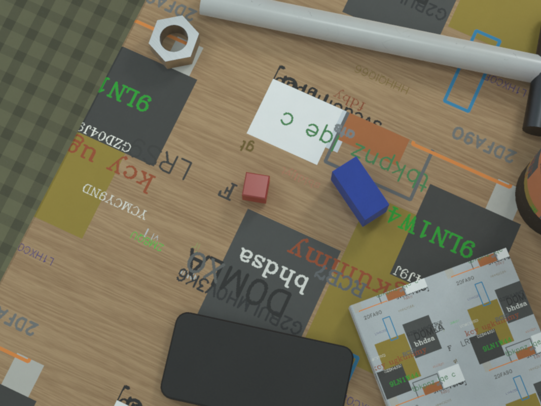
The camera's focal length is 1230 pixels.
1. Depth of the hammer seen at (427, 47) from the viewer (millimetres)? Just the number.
1063
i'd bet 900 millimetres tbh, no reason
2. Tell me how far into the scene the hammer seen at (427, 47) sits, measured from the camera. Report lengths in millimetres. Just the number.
1063
